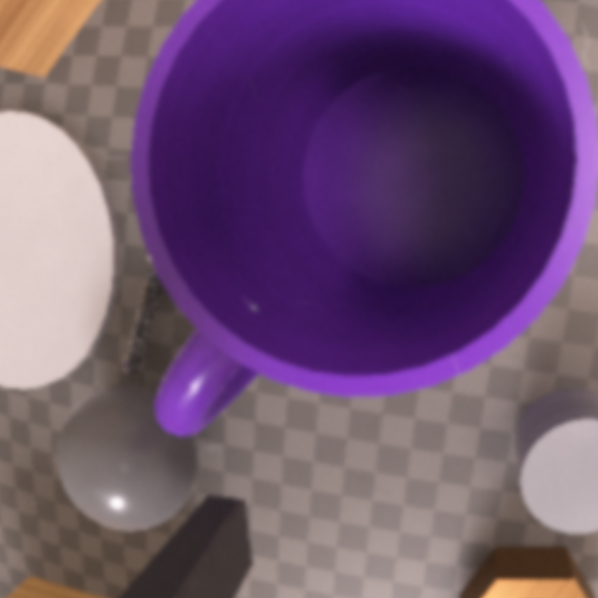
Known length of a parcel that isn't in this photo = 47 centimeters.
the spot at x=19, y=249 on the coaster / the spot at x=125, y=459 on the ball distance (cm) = 8.5
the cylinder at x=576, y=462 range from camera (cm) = 15
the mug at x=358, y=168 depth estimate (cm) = 17.7
